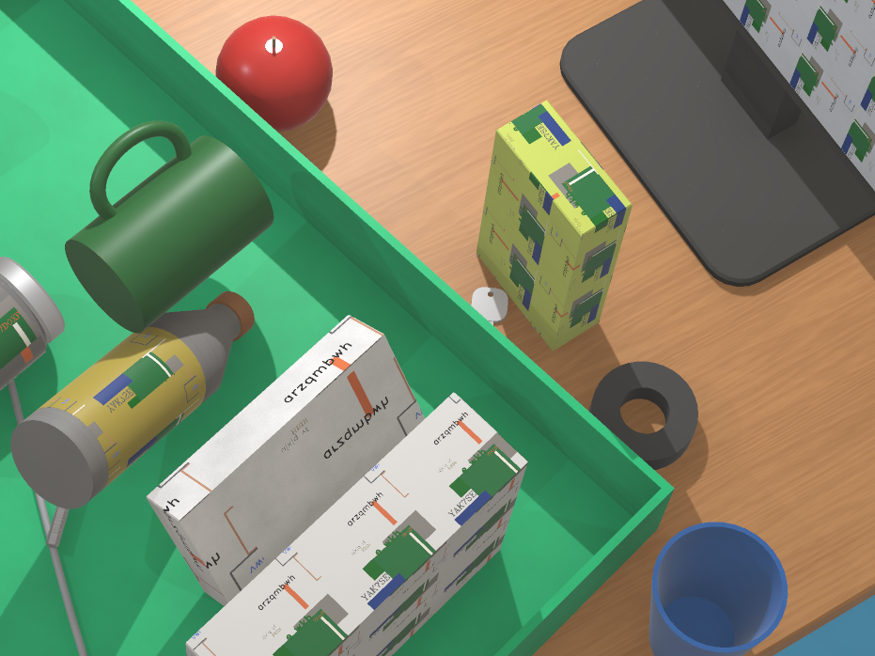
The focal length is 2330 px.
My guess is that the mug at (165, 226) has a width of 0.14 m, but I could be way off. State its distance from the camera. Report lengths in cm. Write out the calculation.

Physical size ≈ 12.5 cm
Endpoints: (77, 277), (232, 150)
Size in pixels = √((232 - 77)² + (277 - 150)²) = 200 px
Distance = focal length · physical size / size in pixels = 2330 · 12.5 / 200 = 145.6 cm
